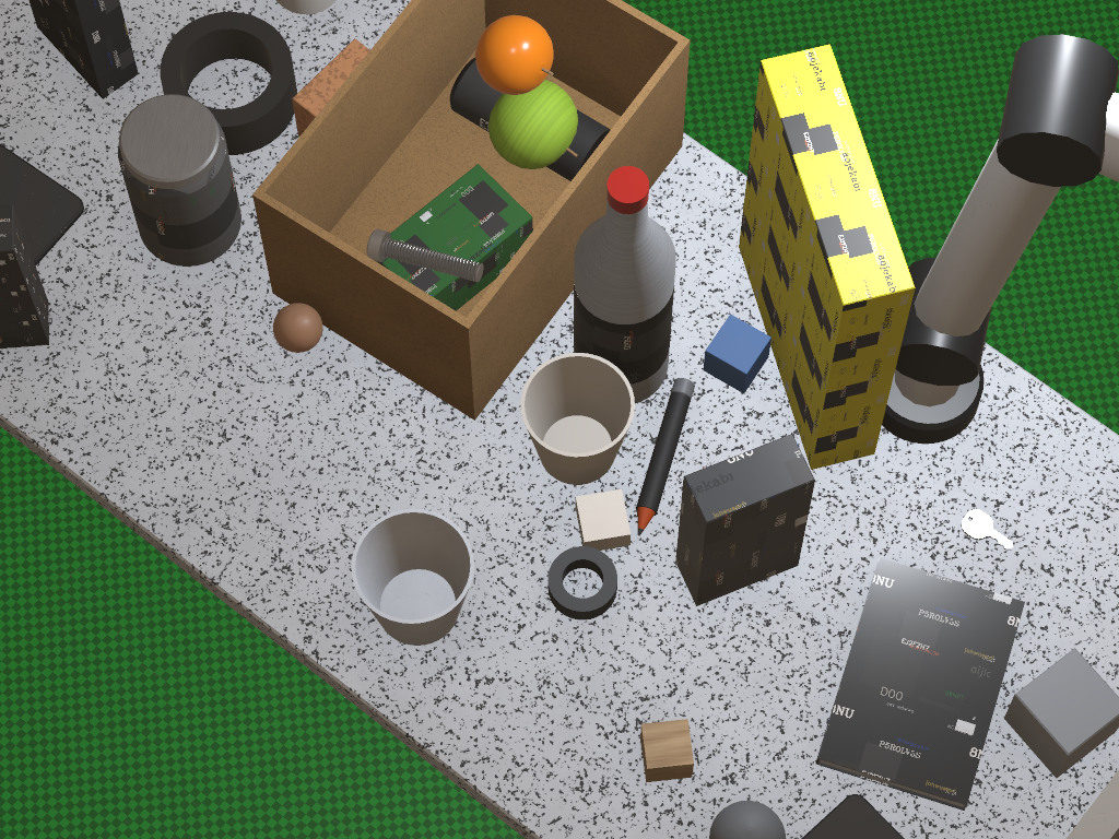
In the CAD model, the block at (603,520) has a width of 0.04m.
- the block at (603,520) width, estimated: 0.04m.
